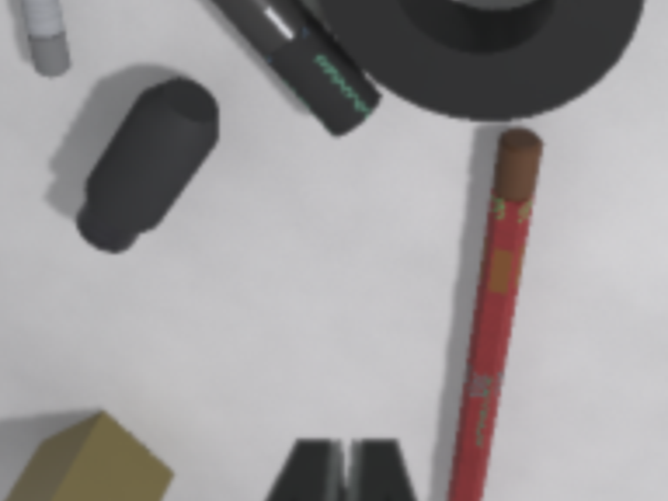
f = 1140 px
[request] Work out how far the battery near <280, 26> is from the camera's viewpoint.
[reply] 0.233 m.
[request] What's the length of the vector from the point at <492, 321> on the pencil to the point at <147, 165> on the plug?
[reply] 0.089 m.
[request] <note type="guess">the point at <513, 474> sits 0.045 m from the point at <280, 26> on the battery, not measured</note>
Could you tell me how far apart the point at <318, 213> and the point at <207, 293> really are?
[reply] 0.045 m.
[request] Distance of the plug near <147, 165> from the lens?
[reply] 0.256 m.
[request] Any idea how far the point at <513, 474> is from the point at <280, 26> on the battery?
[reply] 0.152 m.
